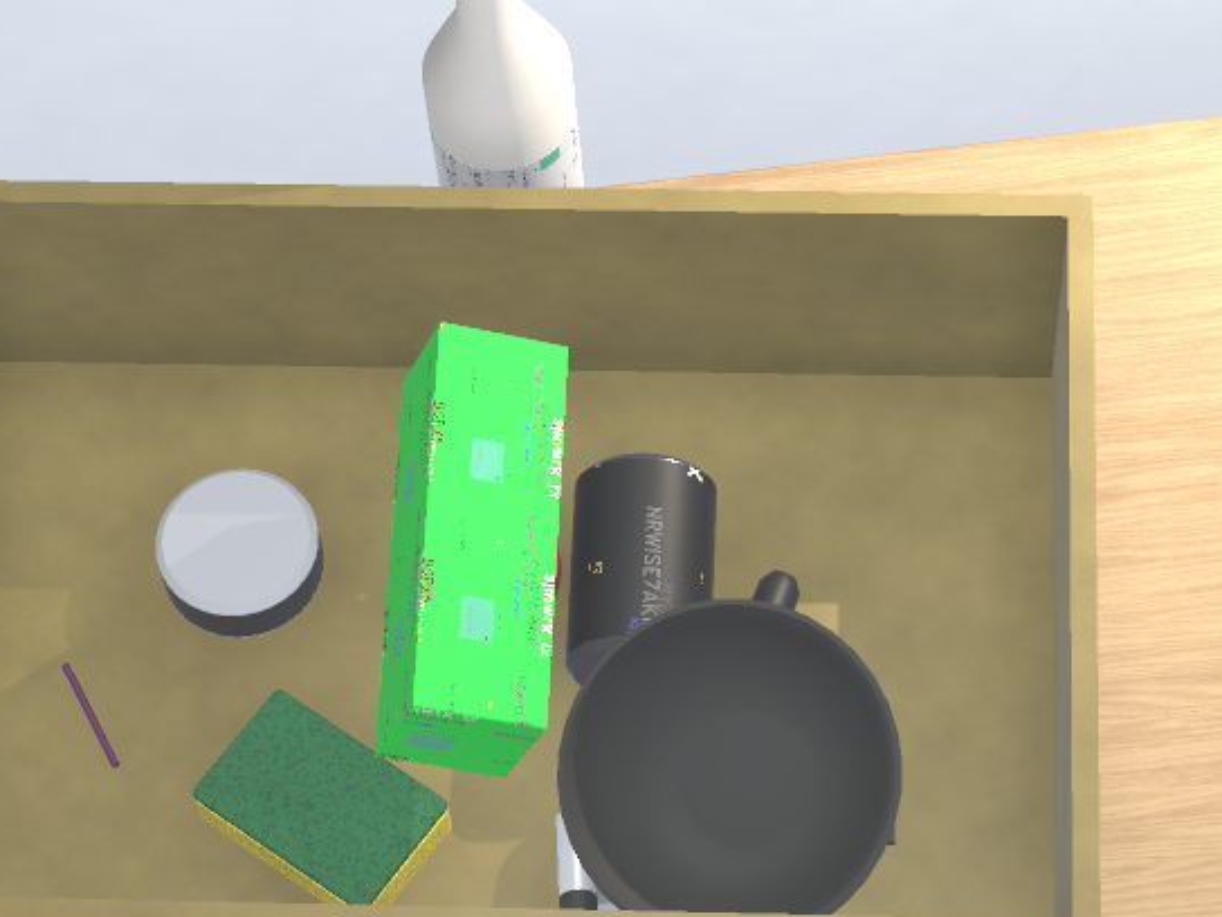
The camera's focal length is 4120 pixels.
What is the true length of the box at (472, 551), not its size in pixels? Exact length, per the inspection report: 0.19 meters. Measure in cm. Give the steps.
Actual size = 19.0 cm (as stated)
No estimate is needed, so the answer is 19.0 cm.
